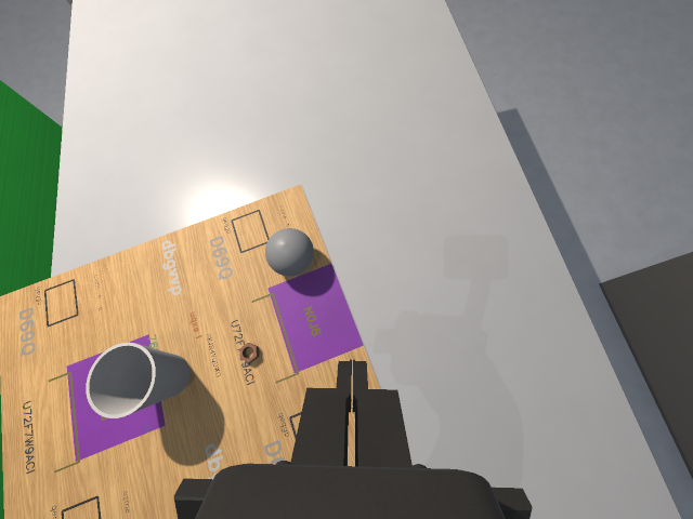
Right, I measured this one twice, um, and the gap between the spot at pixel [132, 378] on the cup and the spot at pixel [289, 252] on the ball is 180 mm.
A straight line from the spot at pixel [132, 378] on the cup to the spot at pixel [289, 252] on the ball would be 180 mm long.
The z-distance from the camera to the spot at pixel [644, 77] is 1250 mm.
